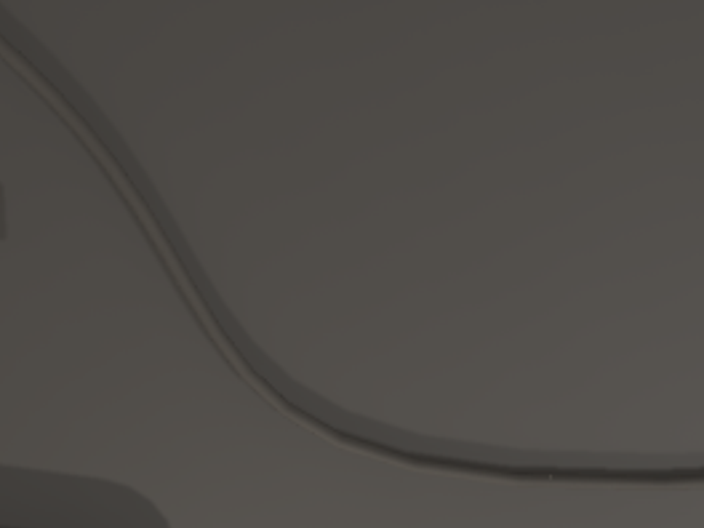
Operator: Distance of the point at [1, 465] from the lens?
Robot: About 248 millimeters.
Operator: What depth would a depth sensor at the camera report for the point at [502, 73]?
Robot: About 252 millimeters.
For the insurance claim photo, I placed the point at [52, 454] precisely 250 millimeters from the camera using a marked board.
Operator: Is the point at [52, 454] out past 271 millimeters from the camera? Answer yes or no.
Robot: No.
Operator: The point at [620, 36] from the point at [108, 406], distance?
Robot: About 172 millimeters.
